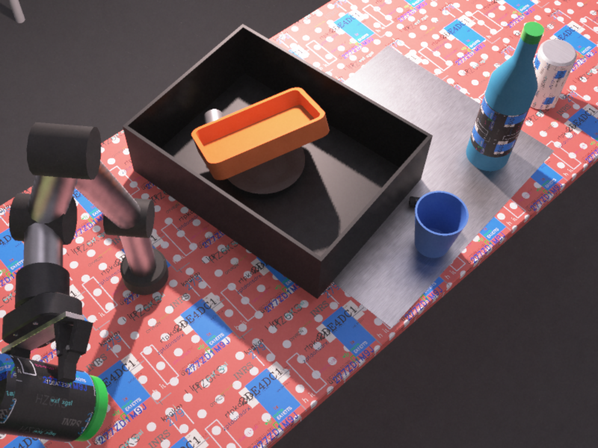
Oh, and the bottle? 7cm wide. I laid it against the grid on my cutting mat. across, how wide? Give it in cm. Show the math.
Physical size = 7.0 cm, as given
Answer: 7.0 cm
